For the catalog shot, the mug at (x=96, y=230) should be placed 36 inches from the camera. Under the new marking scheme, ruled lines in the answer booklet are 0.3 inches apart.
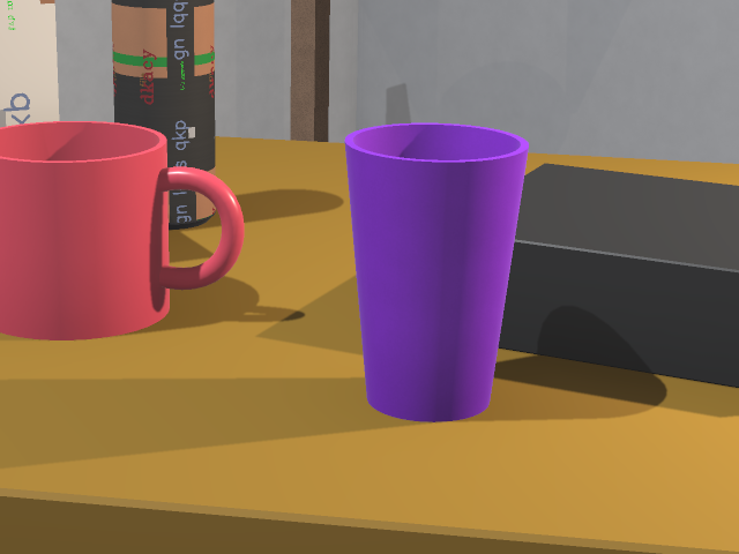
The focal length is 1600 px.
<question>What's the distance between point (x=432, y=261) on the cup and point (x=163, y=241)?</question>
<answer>roughly 6.7 inches</answer>
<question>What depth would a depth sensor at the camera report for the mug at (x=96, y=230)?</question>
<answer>roughly 26.3 inches</answer>
